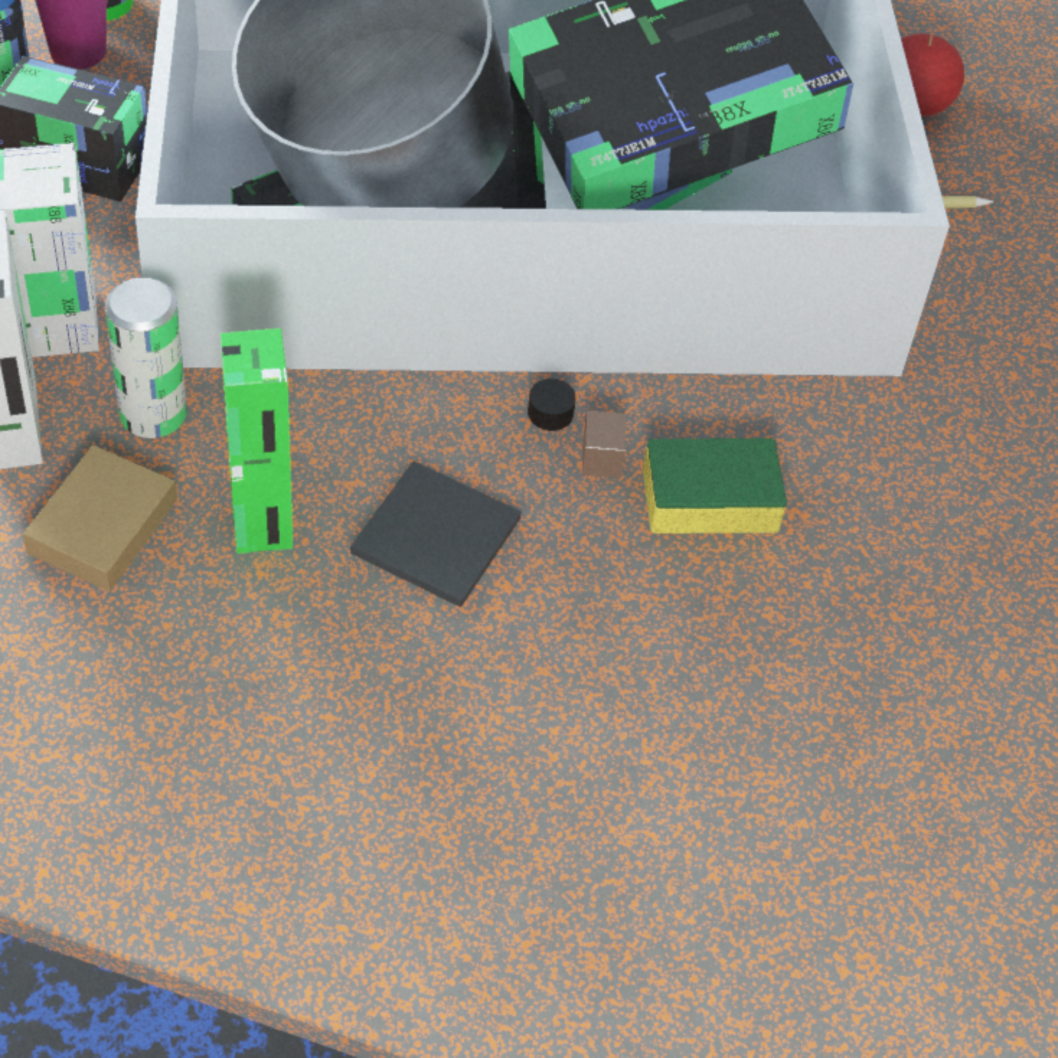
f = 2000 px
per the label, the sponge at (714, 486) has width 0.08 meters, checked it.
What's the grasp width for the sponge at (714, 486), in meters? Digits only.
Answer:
0.08
